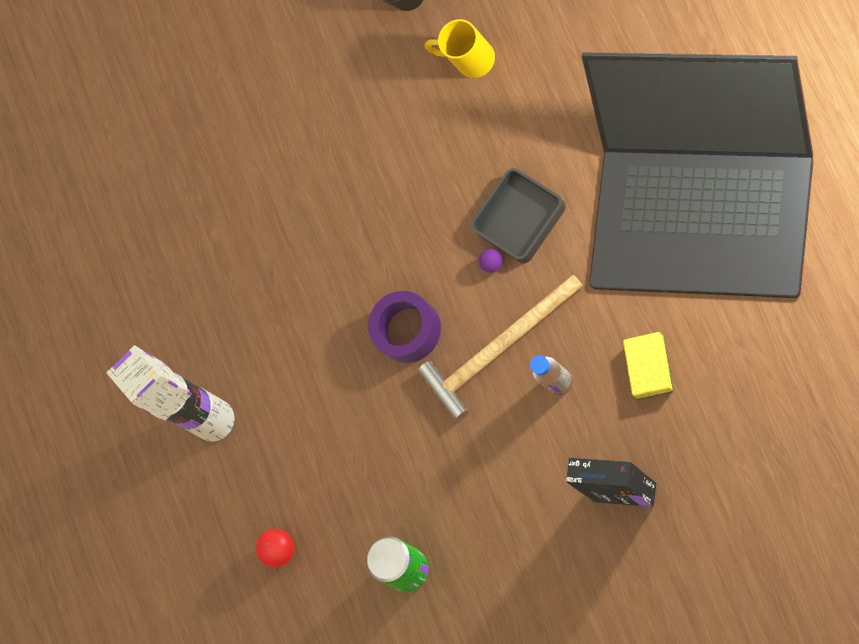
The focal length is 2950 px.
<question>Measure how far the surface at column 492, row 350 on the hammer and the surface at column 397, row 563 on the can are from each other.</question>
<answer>Around 0.4 metres, point to point.</answer>
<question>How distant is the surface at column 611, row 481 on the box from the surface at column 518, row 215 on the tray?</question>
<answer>Close to 0.56 metres.</answer>
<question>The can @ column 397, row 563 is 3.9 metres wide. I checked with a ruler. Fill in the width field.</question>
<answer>About 0.07 metres, going by the photo. Is 3.9 metres a typo?</answer>
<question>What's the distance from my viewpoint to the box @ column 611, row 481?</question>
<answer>Somewhere near 4.6 metres.</answer>
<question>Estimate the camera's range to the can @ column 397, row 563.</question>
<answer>Maybe 4.74 metres.</answer>
